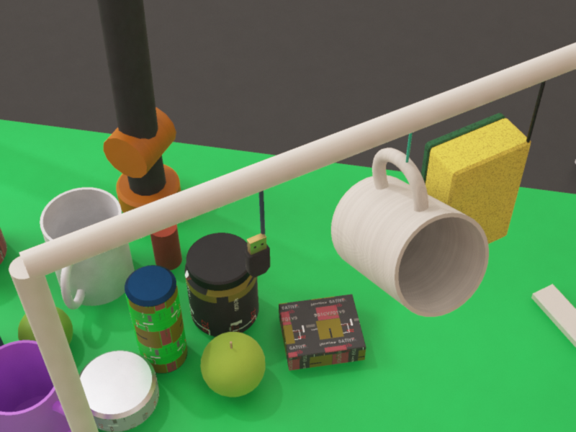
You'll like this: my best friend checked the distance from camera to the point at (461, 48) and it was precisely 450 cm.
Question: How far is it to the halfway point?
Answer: 225 cm.

